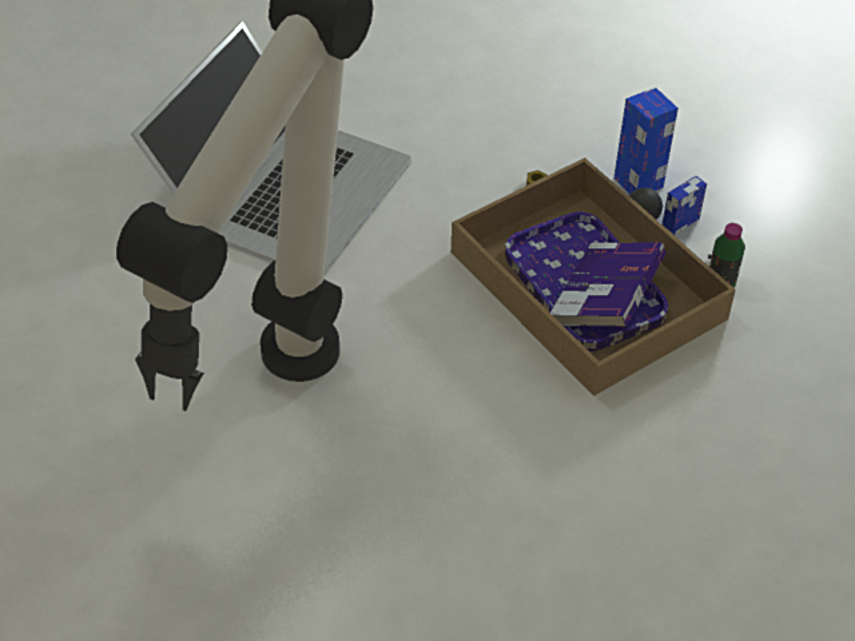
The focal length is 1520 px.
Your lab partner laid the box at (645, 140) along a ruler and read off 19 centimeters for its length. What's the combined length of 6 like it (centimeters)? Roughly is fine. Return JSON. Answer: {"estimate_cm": 114}
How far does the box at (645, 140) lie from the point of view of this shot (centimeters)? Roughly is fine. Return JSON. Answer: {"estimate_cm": 271}
